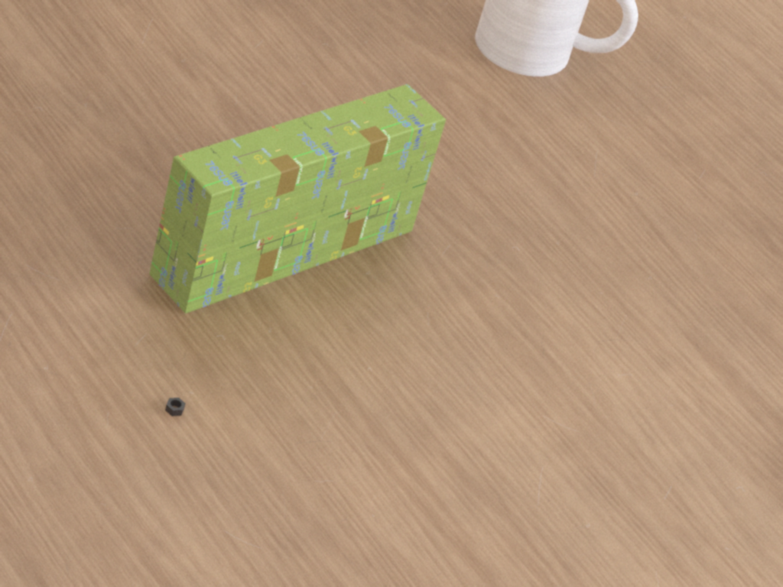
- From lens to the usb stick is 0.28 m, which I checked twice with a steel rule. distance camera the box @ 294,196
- 1.28 m.
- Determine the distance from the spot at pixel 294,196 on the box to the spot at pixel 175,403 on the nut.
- 0.14 m.
